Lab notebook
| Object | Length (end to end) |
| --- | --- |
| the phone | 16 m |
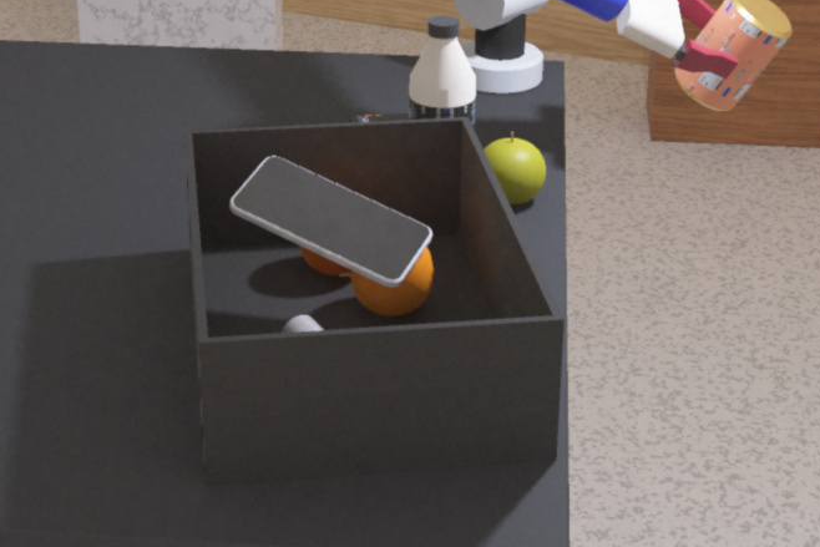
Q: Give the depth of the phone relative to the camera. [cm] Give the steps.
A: 16 m can't be right, so I'll go by the picture.
Physical size ≈ 15.9 cm
Edges: (247, 182), (416, 260)
Size in pixels = √((416 − 247)² + (260 − 182)²) = 186 px
Focal length ≈ 1660 px
Distance from the camera = focal length × physical size ÷ size in pixels = 1660 × 15.9 ÷ 186 = 141.9 cm
